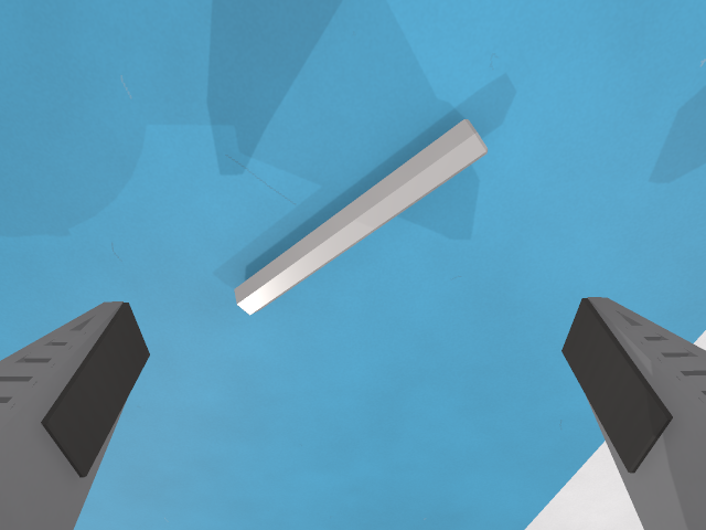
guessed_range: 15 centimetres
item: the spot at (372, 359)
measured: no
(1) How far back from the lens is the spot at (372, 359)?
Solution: Roughly 13.4 centimetres.
